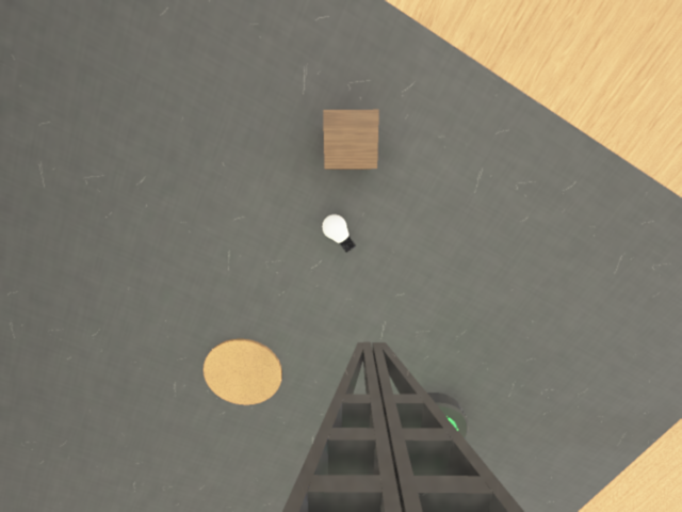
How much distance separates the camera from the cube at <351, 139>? About 227 mm.
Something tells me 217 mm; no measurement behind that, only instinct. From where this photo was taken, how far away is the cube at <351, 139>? Around 227 mm.
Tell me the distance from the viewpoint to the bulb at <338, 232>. 272 mm.
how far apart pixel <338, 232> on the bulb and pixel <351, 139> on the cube That's roughly 87 mm.
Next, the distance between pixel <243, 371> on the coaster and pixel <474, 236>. About 320 mm.
